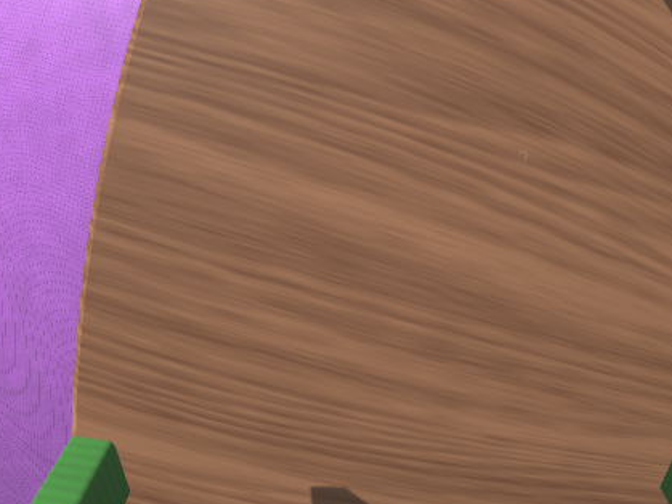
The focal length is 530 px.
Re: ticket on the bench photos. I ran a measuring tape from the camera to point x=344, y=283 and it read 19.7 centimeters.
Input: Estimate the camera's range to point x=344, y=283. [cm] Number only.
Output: 19.7
